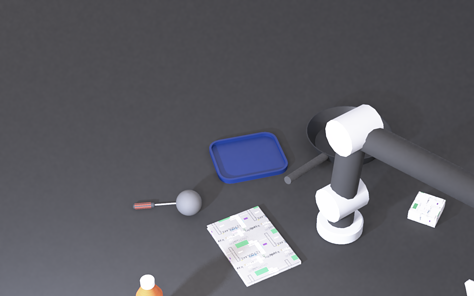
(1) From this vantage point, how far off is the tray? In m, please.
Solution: About 2.25 m from the camera.
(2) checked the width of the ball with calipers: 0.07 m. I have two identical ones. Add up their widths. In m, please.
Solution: That would be 0.14 m.
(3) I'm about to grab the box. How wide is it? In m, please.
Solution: 0.08 m
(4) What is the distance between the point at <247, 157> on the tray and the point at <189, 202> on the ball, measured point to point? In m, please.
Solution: Straight line: 0.3 m.
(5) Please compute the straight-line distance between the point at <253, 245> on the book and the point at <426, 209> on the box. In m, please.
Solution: It comes to 0.49 m.
